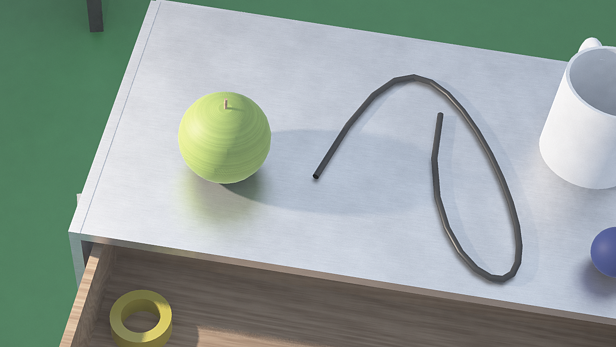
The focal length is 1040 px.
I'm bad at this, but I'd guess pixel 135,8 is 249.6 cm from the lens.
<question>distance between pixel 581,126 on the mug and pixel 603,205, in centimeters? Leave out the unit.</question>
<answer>7.7</answer>
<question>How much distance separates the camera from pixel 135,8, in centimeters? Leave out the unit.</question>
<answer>274</answer>
